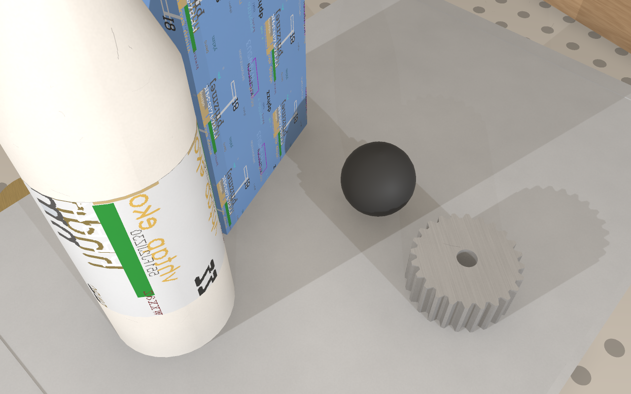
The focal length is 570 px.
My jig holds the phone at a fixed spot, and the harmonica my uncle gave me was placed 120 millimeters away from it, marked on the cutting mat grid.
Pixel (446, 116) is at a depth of 363 millimeters.
